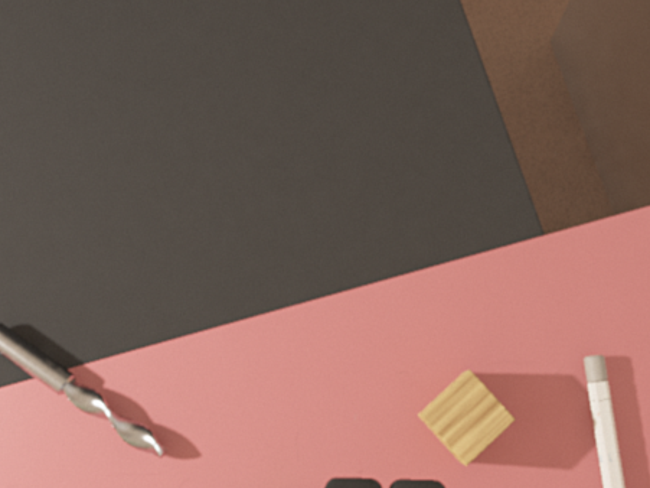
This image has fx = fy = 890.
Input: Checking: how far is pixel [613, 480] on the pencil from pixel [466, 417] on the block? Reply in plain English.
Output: Straight-line distance, pixel [613, 480] on the pencil to pixel [466, 417] on the block: 8.8 cm.
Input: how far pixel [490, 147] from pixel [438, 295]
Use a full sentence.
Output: The direct distance between pixel [490, 147] and pixel [438, 295] works out to 8.8 cm.
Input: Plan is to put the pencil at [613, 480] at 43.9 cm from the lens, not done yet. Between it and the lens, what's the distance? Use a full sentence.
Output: The range from the camera to the pencil at [613, 480] is 44.1 cm.
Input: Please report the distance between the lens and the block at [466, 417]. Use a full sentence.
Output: The distance from the camera to the block at [466, 417] is 42.8 cm.
